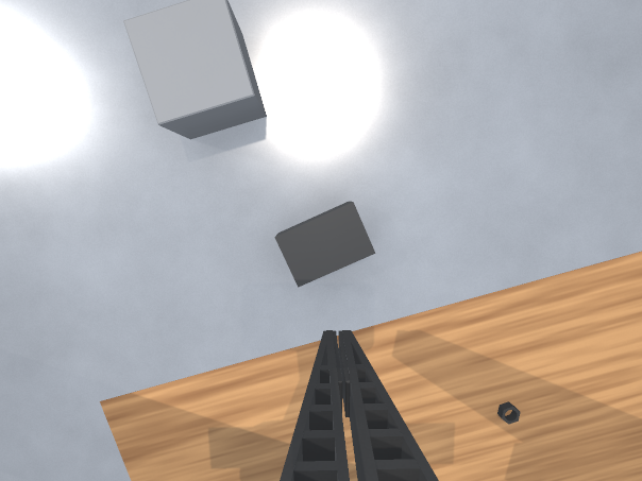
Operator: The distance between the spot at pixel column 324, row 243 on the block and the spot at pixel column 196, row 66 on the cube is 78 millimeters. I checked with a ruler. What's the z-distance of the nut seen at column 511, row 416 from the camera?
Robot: 175 millimeters.
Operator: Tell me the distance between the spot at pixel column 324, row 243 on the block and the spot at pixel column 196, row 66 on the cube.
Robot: 78 millimeters
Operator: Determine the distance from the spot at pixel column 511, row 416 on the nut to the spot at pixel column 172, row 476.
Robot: It comes to 167 millimeters.
